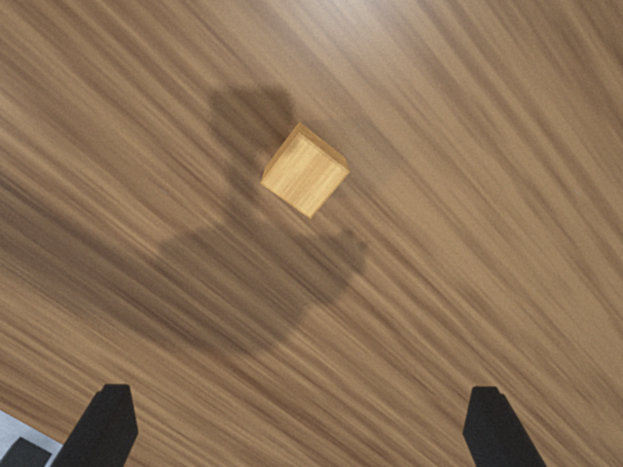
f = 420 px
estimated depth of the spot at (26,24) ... 19.9 cm
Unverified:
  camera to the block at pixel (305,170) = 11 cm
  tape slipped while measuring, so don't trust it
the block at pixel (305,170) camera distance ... 19.9 cm
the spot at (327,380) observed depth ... 29.3 cm
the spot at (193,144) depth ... 22.3 cm
